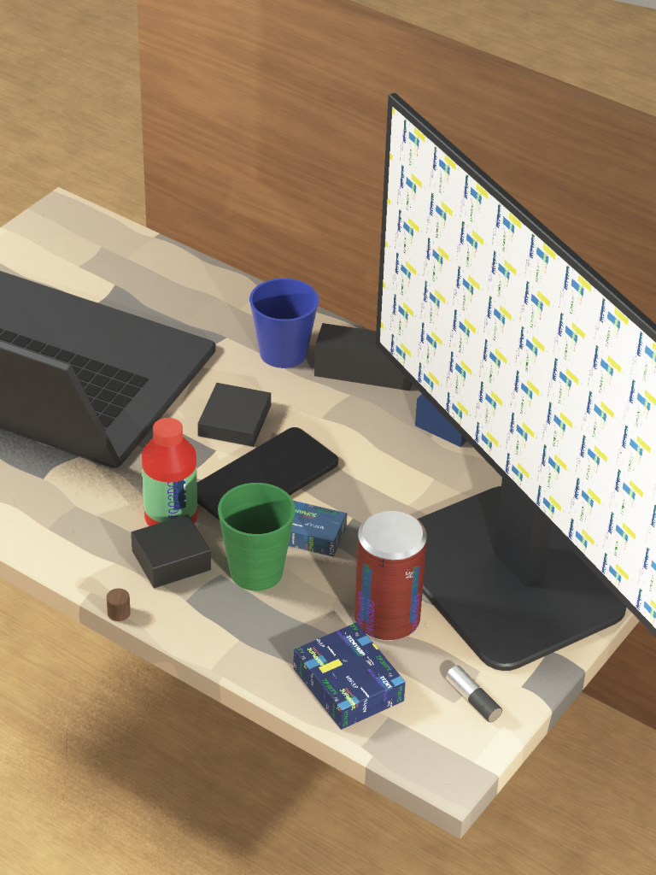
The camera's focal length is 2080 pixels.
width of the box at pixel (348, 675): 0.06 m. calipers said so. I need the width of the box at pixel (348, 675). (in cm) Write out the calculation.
Actual size = 6.0 cm (as stated)
So the width is 6.0 cm.
